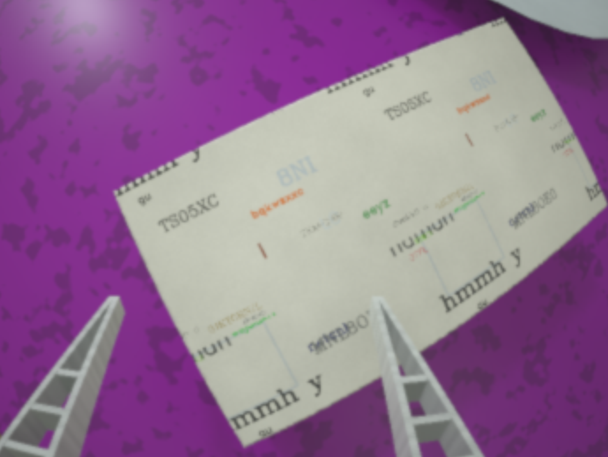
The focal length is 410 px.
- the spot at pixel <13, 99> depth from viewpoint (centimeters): 14.2
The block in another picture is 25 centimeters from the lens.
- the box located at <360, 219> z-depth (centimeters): 11.6
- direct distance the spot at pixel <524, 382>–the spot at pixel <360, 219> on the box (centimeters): 11.6
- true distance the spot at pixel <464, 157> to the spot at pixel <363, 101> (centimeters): 3.7
